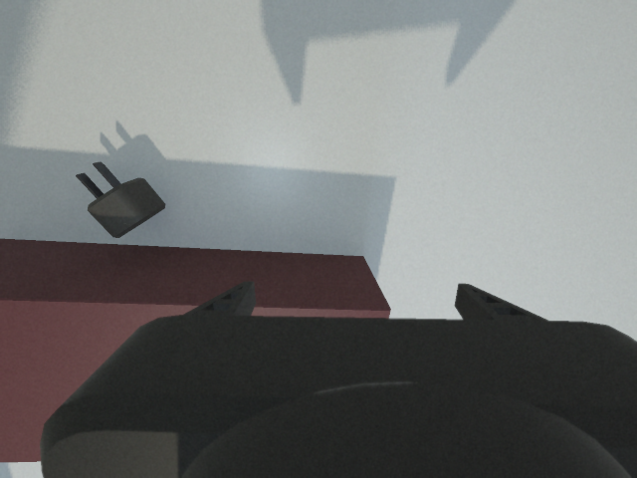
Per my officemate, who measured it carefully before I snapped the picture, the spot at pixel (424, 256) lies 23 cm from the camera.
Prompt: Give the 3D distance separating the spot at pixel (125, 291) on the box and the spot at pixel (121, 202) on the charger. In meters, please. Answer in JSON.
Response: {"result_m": 0.05}

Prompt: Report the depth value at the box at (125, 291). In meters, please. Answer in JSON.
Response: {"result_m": 0.154}

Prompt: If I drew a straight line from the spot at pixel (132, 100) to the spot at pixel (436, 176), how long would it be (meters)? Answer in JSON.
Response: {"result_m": 0.203}

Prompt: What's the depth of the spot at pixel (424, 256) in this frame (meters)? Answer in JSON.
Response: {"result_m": 0.23}

